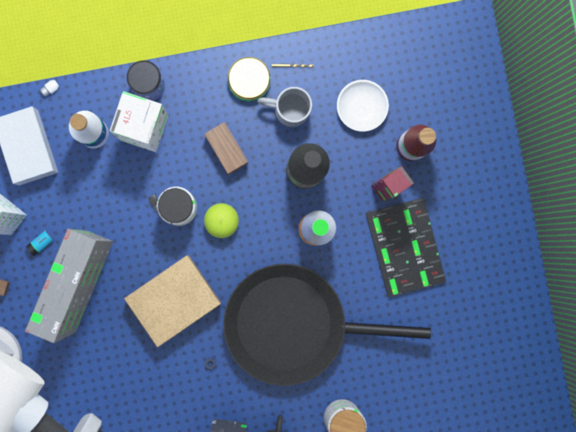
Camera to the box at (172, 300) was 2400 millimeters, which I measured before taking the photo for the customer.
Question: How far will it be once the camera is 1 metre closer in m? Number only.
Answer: 1.4

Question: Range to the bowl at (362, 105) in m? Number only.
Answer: 2.48

